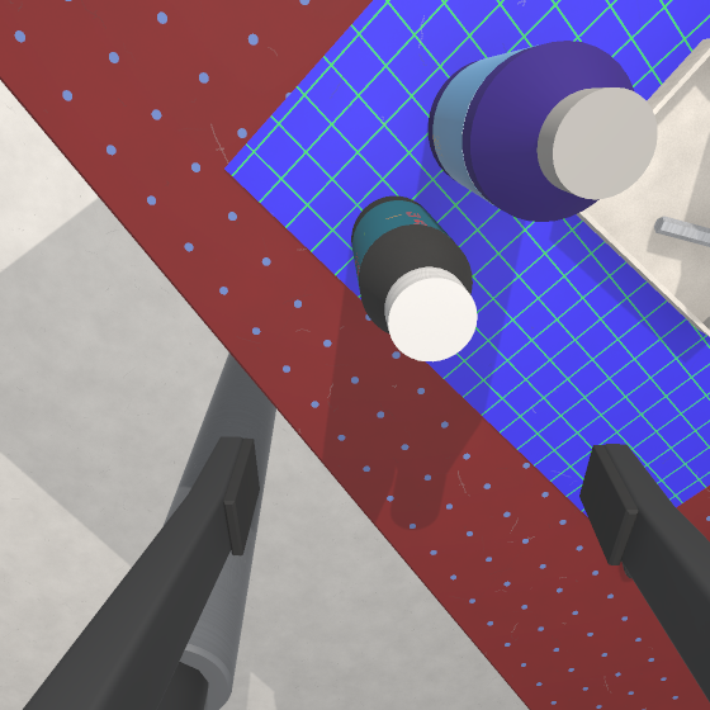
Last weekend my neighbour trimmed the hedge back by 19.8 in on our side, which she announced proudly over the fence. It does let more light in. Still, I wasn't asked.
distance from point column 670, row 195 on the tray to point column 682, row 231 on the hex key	0.8 in.
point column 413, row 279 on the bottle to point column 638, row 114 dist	3.1 in.
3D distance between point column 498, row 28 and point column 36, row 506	46.2 in.
